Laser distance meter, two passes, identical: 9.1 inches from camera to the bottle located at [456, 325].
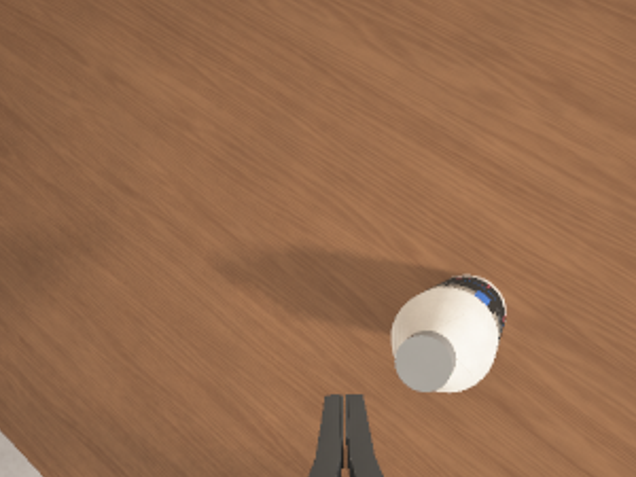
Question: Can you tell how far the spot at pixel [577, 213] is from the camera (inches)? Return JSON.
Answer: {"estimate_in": 12.7}

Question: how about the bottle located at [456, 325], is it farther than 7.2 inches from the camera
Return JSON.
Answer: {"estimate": true}

